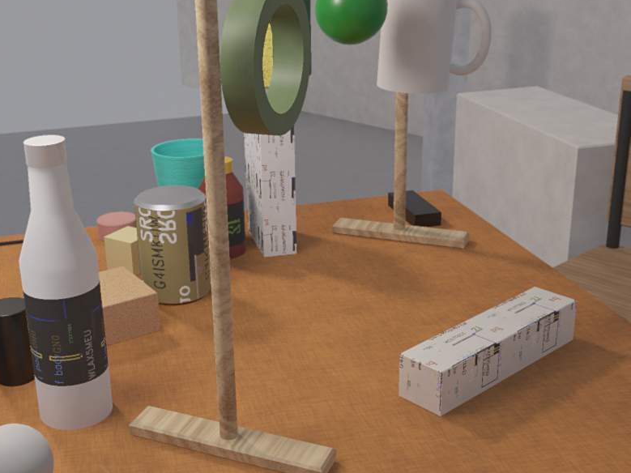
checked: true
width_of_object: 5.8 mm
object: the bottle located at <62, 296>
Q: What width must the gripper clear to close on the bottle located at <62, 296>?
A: 5.8 mm can't be right. It looks like about 5.8 centimeters.
